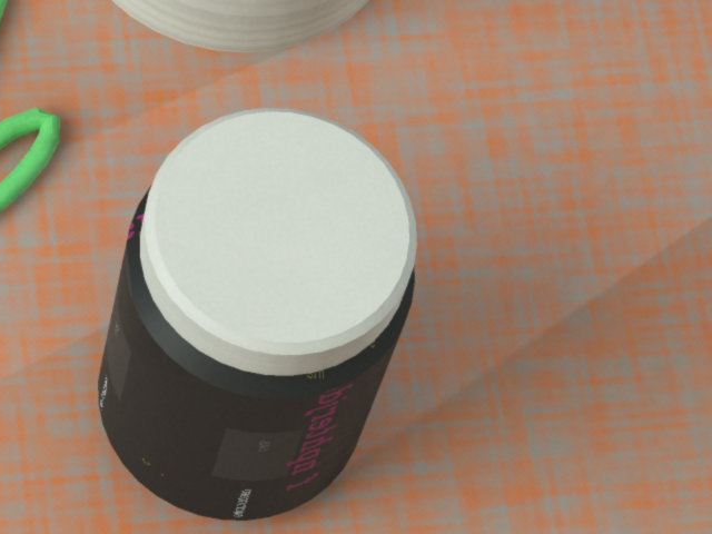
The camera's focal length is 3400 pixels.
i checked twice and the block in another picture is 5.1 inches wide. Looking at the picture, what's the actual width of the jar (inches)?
2.5 inches
